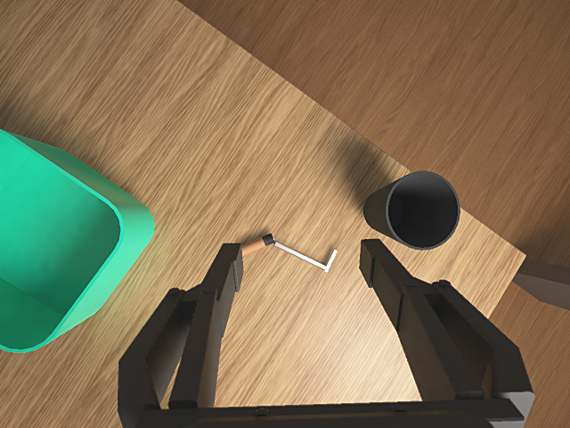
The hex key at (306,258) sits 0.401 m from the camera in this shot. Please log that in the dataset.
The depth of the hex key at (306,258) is 0.401 m.
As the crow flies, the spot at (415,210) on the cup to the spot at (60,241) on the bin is 0.486 m.
